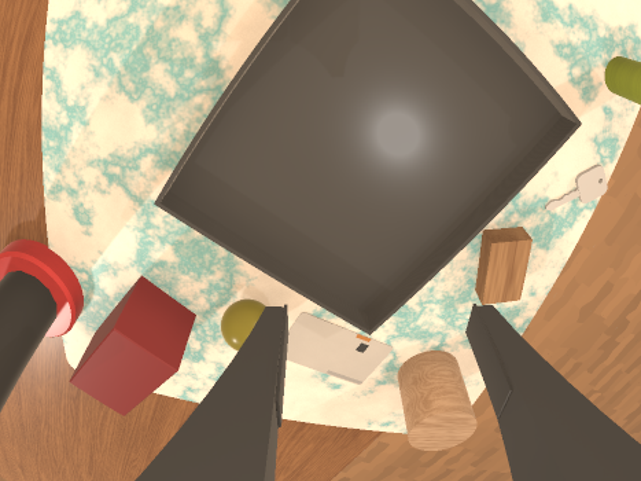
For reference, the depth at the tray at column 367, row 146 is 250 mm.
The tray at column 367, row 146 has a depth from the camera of 250 mm.
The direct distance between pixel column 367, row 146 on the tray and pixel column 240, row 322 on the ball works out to 141 mm.
